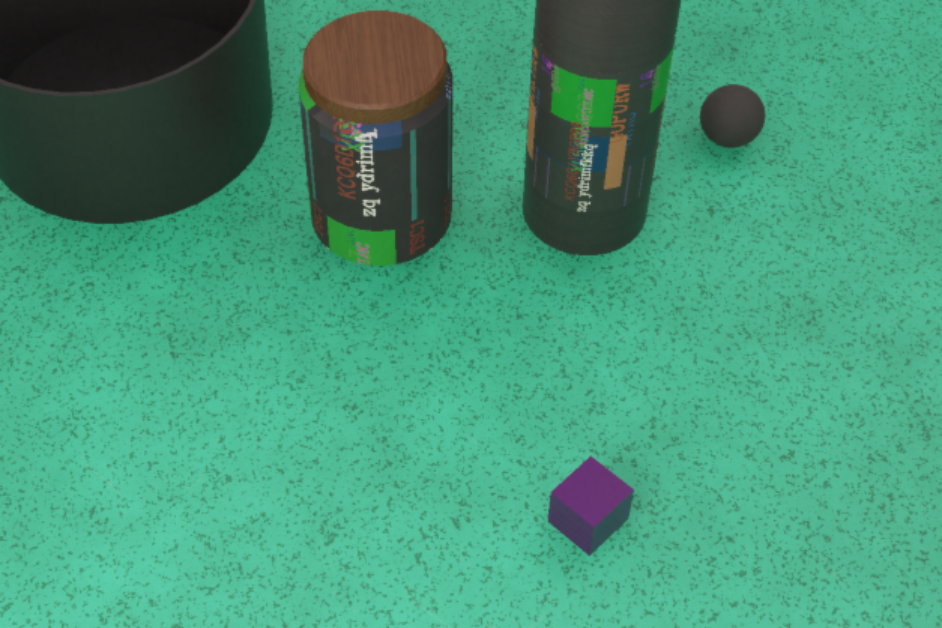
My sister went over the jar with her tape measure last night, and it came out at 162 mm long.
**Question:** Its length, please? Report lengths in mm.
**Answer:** 162 mm.

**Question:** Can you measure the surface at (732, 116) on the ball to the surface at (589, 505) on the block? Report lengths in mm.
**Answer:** I get 313 mm.

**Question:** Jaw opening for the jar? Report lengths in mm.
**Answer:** 89 mm

